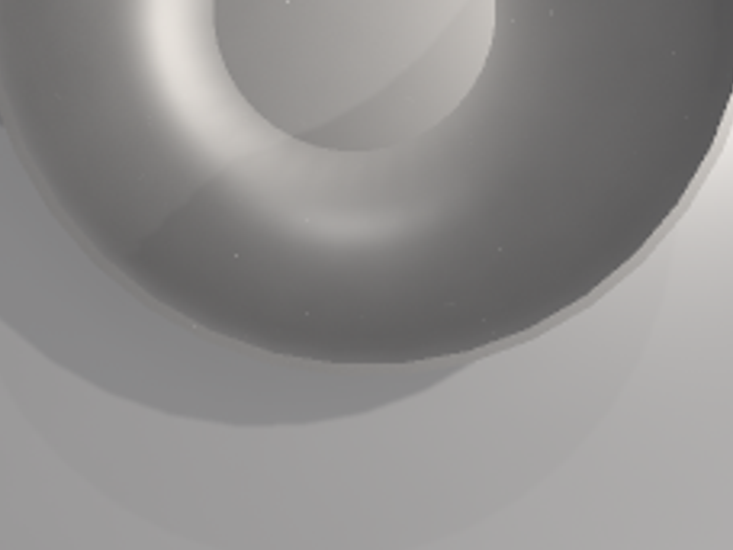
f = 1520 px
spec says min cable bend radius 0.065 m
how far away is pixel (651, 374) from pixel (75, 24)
about 0.187 m
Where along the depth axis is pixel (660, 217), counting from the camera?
about 0.386 m
